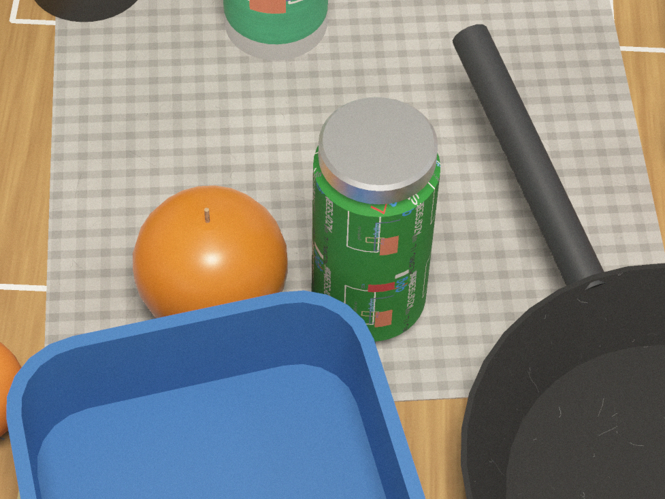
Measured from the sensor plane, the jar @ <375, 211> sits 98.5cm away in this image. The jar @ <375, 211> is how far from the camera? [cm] 98.5
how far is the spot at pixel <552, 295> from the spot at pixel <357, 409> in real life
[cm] 14.3
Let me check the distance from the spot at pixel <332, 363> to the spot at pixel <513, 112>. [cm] 20.6
